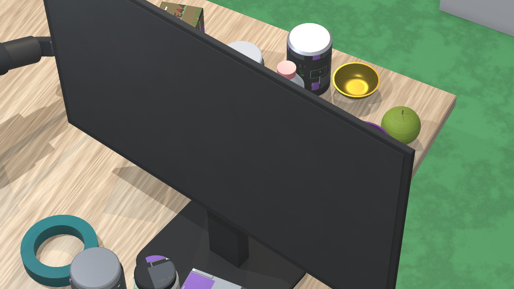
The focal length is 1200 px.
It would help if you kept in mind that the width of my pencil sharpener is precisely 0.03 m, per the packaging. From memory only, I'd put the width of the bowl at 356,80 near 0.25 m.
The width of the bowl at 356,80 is 0.08 m.
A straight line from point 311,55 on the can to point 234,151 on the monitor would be 0.42 m long.
